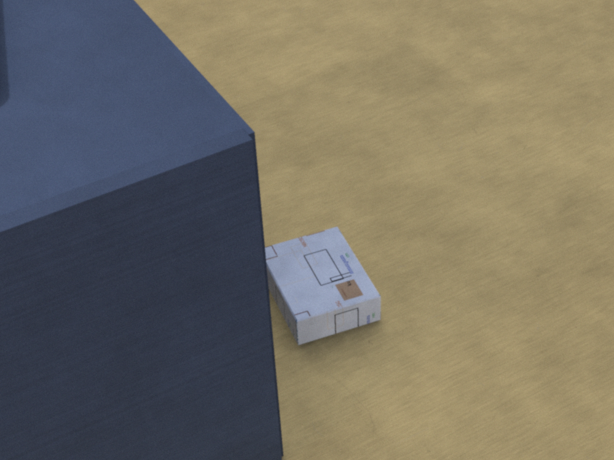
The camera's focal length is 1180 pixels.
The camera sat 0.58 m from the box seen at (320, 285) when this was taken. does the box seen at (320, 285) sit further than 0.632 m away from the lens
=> No.
